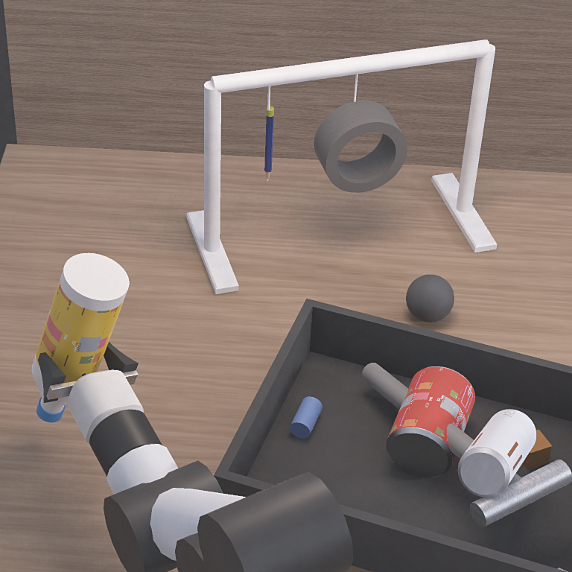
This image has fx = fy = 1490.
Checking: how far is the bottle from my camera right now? 5 feet, roughly.
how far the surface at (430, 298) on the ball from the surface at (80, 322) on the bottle My estimate is 1.6 feet.
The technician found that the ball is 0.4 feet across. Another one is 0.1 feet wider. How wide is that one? That comes to 0.5 feet.
